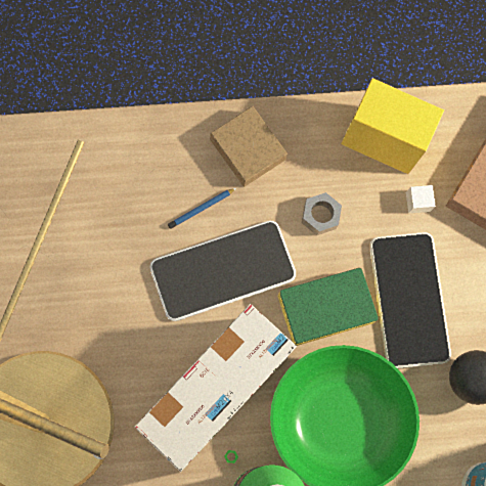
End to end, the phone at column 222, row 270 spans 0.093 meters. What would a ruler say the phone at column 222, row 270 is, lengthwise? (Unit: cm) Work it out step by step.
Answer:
True size ≈ 9.3 cm (as stated)
So the length is 9.3 cm.
